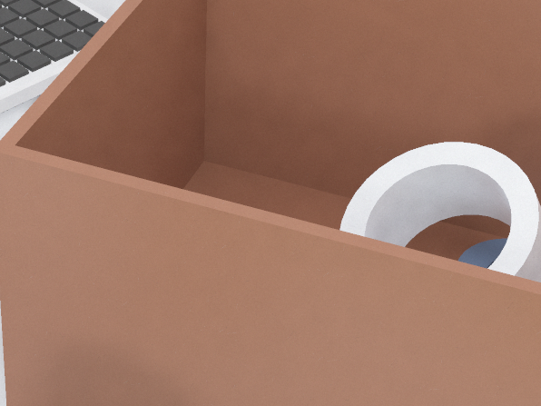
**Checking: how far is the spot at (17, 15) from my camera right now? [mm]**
1349 millimetres

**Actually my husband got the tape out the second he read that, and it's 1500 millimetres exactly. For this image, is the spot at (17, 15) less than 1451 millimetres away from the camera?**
nope

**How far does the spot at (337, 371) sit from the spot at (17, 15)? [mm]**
546 millimetres

